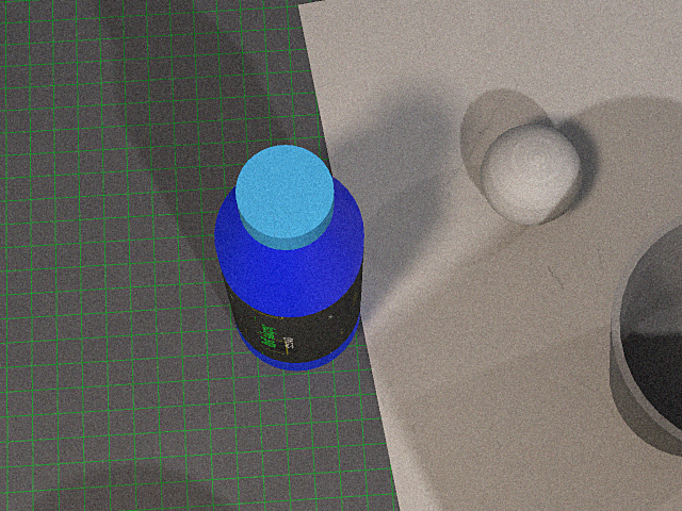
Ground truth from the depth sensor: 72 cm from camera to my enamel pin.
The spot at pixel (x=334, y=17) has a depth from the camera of 64.9 cm.
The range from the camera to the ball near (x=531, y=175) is 58.9 cm.
